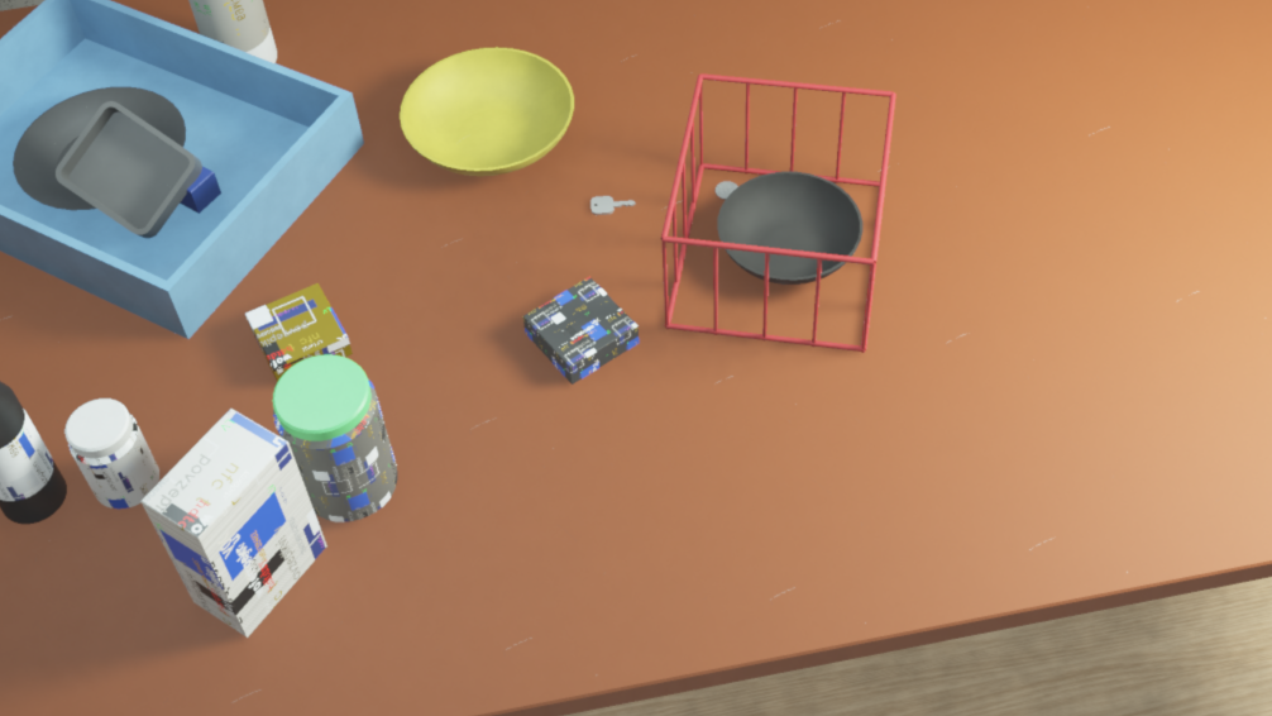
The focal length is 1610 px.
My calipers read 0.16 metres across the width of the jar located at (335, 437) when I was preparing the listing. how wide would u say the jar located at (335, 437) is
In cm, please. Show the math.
Physical span = 16.0 cm (your figure)
No estimate is needed, so the answer is 16.0 cm.
